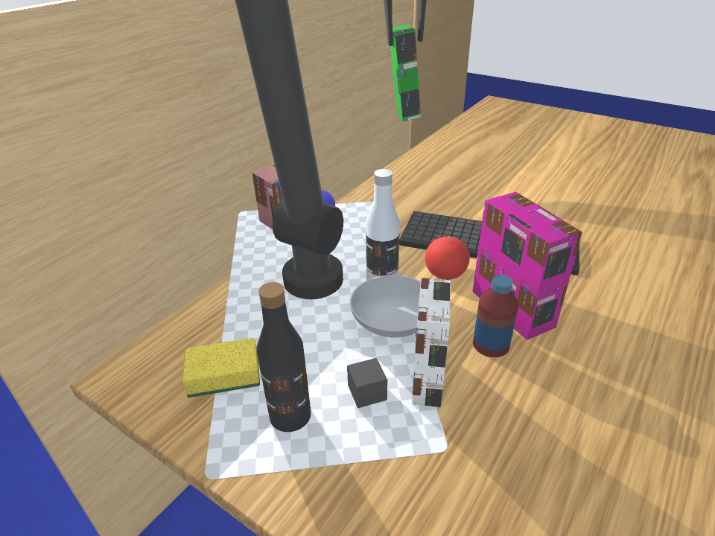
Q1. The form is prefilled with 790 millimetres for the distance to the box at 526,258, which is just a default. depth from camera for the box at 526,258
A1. 809 millimetres

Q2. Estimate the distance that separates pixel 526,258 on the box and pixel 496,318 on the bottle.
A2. 107 millimetres

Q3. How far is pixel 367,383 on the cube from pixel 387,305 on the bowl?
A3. 226 millimetres

